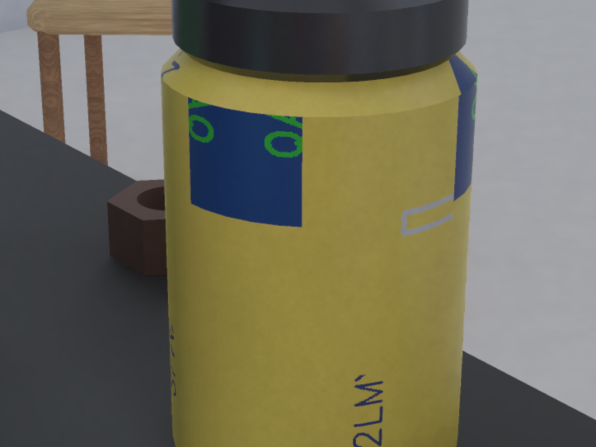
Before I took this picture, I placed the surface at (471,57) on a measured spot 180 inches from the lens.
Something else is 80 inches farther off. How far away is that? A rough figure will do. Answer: That comes to 260 inches.
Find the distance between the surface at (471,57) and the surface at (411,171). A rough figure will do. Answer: Between the surface at (471,57) and the surface at (411,171), the distance is 169 inches.
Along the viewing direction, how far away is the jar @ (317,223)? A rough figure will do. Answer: The depth of the jar @ (317,223) is 14 inches.
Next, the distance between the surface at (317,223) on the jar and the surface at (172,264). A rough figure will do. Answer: The 3D distance between the surface at (317,223) on the jar and the surface at (172,264) comes to 2 inches.
